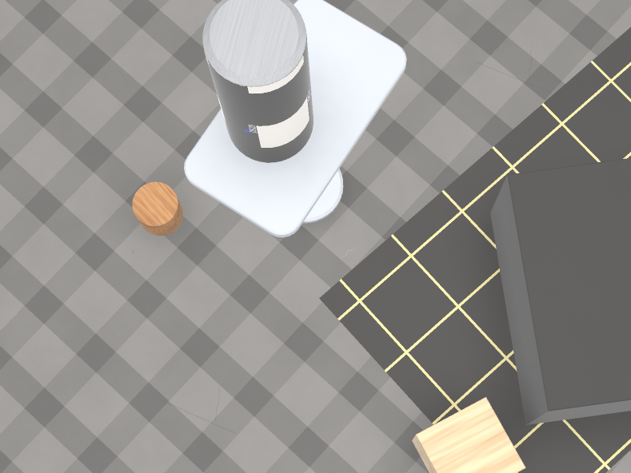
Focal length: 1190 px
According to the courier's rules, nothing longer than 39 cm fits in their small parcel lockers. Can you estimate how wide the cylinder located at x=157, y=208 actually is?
Just about 3 cm.
